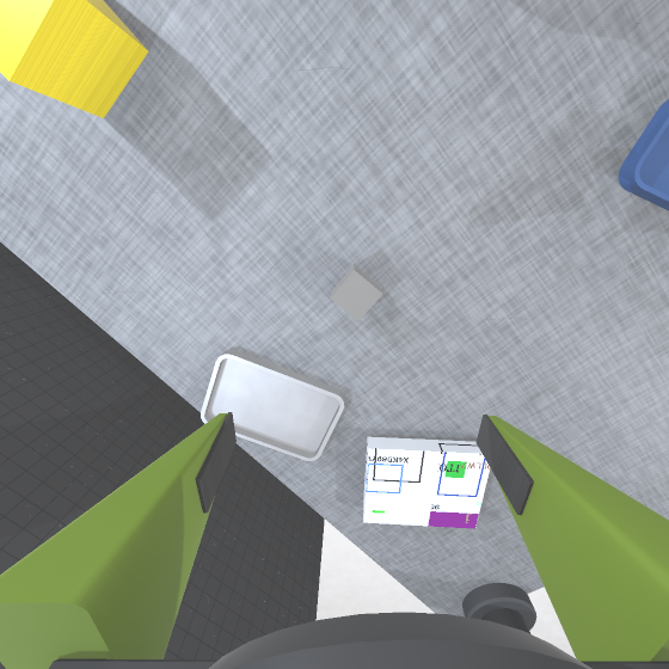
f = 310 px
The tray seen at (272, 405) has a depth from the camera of 33.3 cm.
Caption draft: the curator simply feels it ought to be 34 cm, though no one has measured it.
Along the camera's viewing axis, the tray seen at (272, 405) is 33.3 cm out.
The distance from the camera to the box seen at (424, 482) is 33.8 cm.
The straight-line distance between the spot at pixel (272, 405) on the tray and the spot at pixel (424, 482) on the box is 18.2 cm.
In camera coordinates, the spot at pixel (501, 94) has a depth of 23.2 cm.
